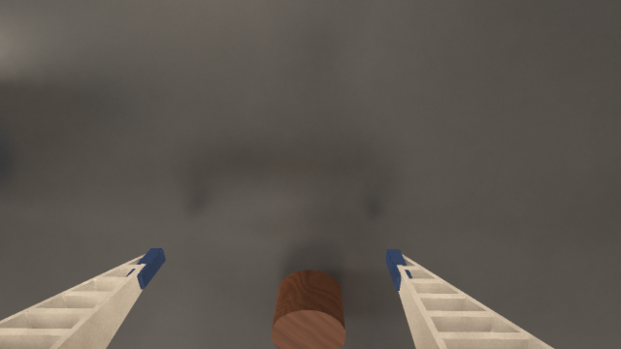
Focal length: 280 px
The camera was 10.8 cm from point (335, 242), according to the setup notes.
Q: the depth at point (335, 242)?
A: 10.8 cm.
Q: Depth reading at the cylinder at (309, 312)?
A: 9.7 cm.
